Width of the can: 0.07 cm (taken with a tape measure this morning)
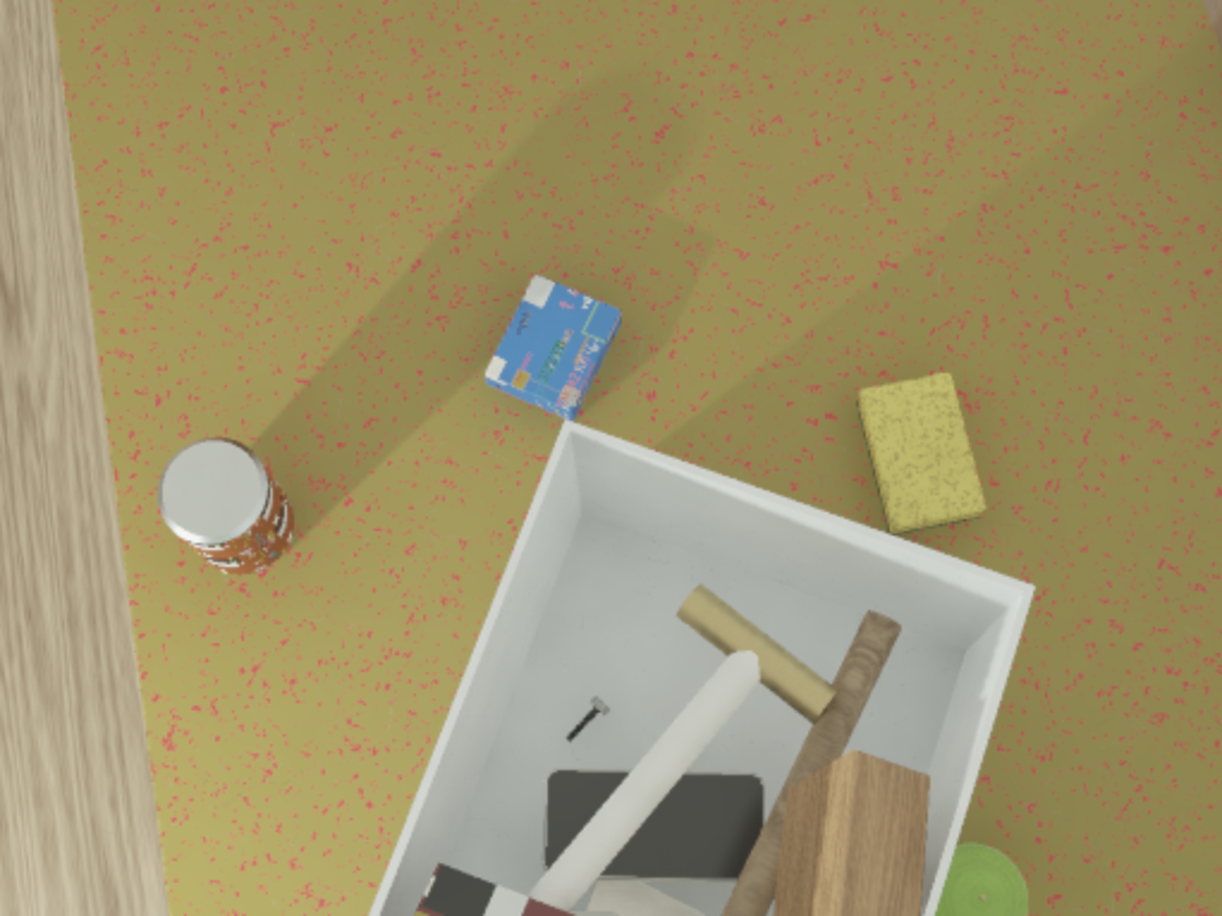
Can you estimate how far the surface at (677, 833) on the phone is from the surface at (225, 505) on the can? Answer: 0.37m
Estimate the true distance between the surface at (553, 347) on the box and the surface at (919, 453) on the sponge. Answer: 0.27m
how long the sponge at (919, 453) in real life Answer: 0.11m
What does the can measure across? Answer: 0.07 cm can't be right. It looks like about 0.07m.
